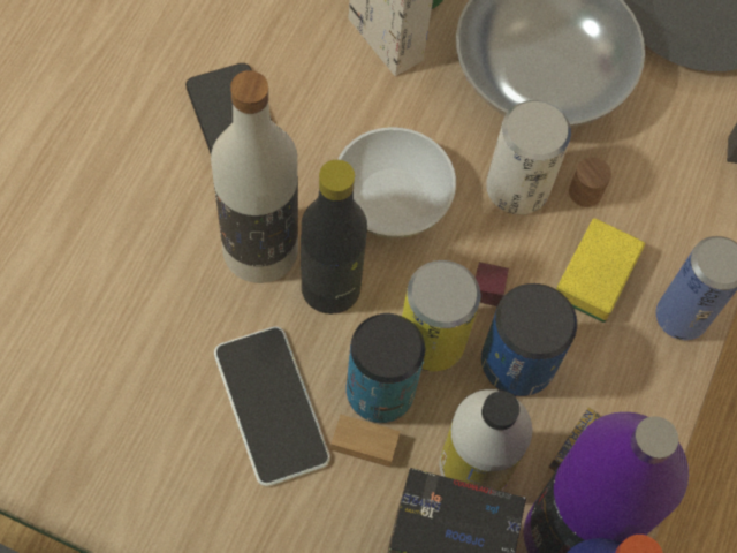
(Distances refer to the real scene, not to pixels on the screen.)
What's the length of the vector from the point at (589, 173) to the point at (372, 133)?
222 millimetres.
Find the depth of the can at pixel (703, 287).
1158 millimetres.
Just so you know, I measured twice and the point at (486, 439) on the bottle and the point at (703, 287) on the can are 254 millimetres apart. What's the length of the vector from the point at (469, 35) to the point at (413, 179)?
174 millimetres.
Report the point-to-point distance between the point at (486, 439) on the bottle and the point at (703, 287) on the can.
254 millimetres.
